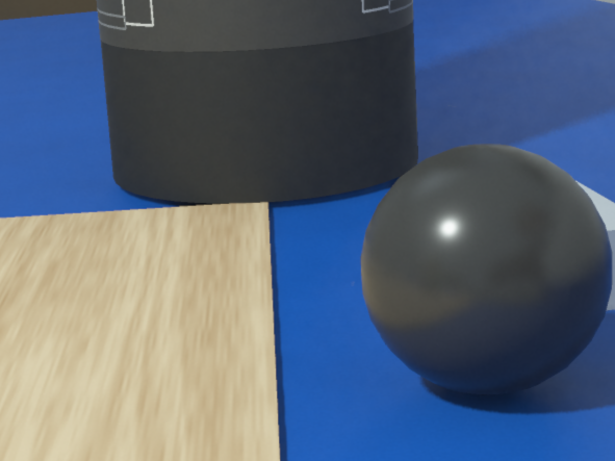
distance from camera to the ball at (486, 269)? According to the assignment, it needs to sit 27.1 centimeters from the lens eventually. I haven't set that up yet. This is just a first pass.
23.3 centimeters, roughly.

